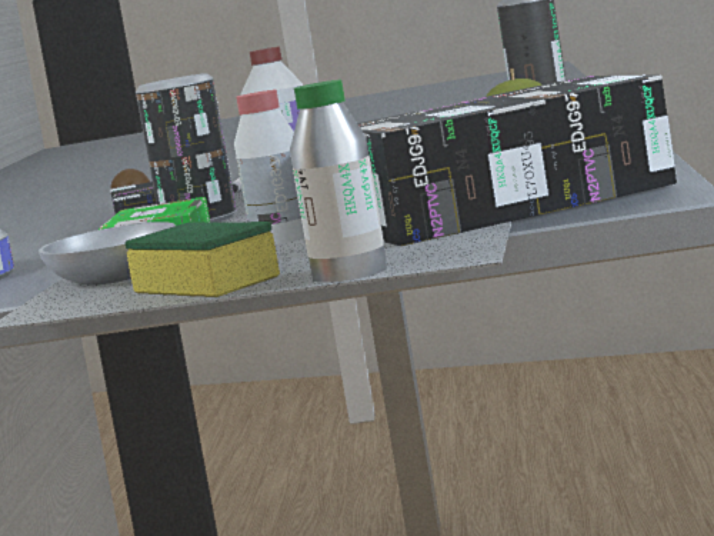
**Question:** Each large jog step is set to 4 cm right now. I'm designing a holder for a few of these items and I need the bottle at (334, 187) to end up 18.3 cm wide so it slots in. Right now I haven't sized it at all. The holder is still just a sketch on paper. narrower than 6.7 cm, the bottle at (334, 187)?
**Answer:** Yes

